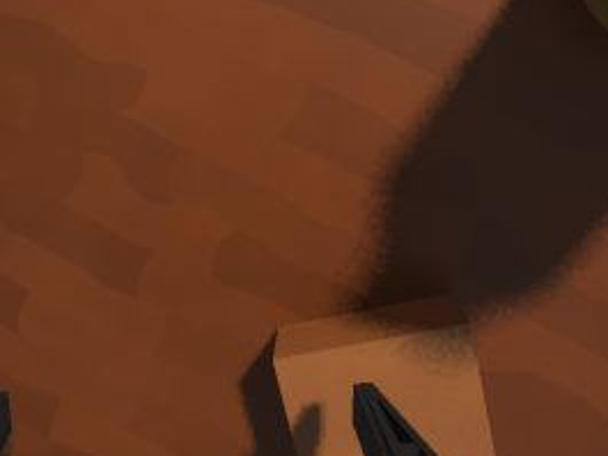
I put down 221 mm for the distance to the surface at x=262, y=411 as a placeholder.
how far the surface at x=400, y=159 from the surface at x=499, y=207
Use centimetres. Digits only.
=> 2.7
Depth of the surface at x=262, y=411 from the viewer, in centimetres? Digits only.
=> 19.8
